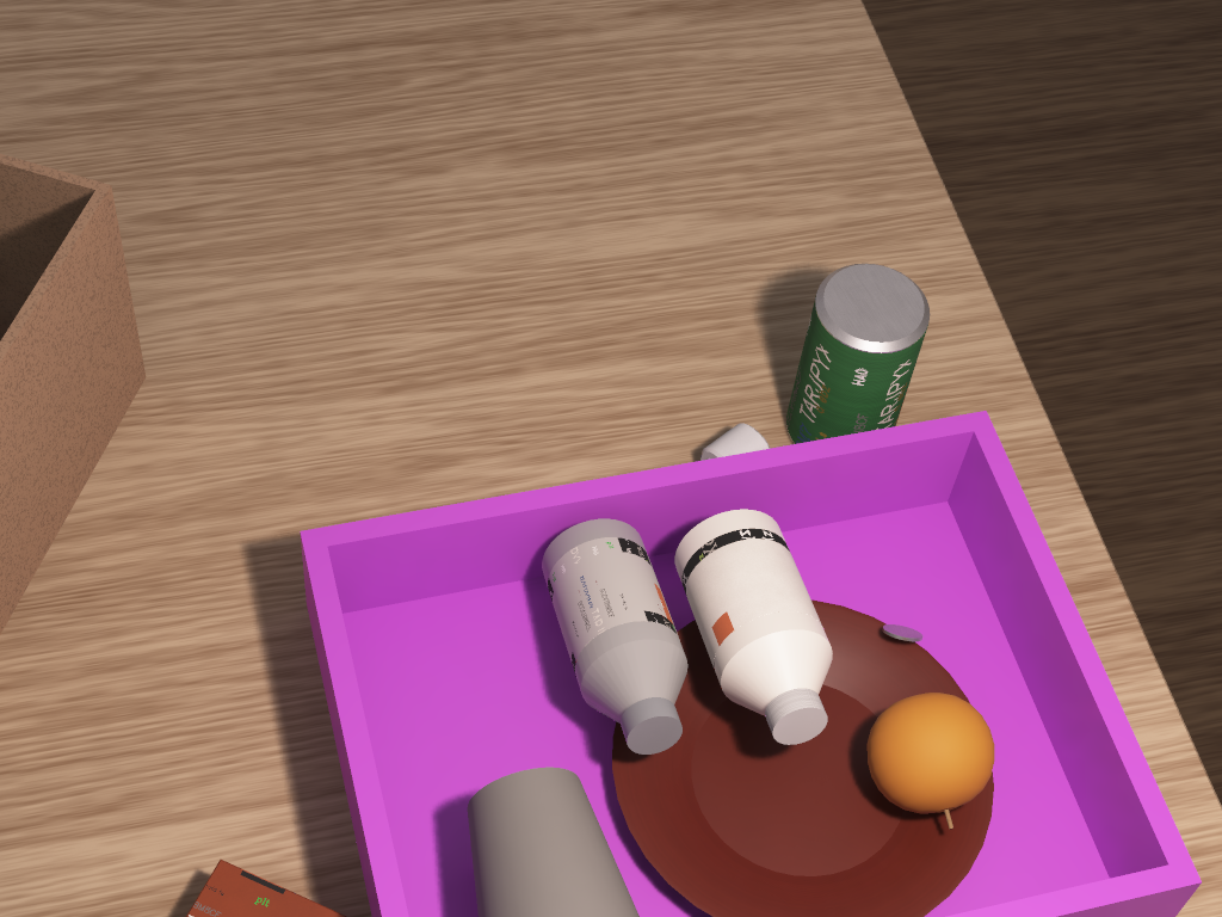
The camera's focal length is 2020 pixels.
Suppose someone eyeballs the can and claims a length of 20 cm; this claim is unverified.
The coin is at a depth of 112.7 cm.
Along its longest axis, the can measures 10.4 cm.
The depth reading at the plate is 109.1 cm.
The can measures 6.4 cm across.
